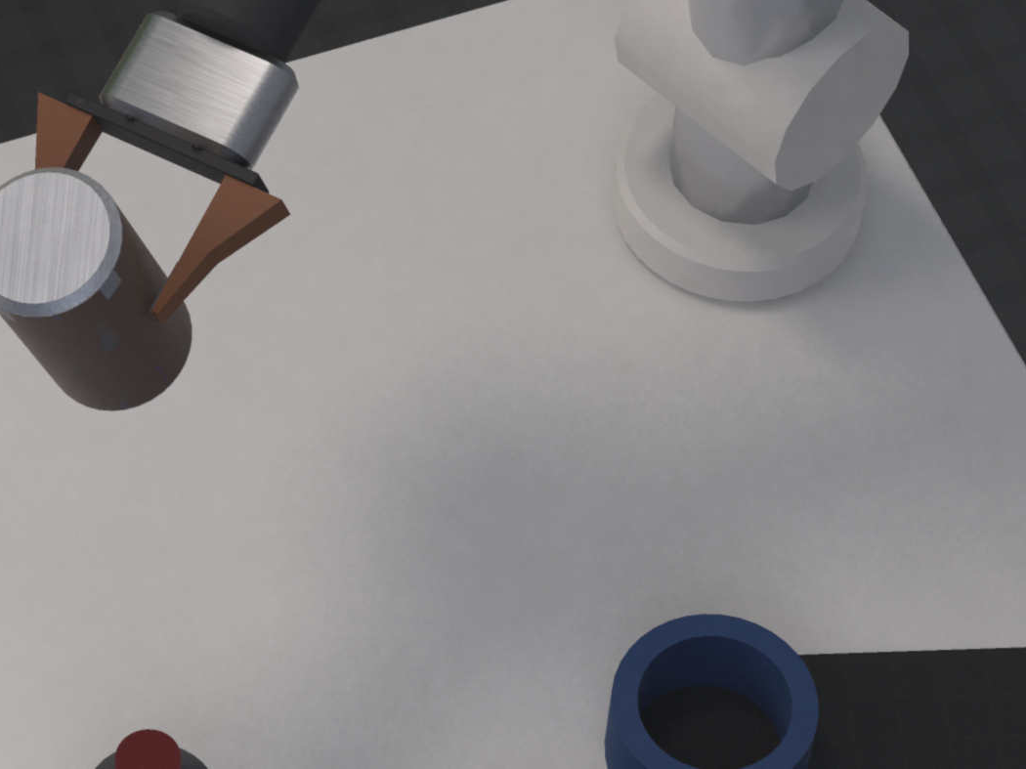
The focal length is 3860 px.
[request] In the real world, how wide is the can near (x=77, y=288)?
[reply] 0.06 meters
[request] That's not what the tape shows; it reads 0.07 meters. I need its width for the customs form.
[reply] 0.07 meters
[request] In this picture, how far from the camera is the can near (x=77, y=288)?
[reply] 1.71 meters
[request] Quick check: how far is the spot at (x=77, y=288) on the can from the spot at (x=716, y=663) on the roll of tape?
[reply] 0.54 meters
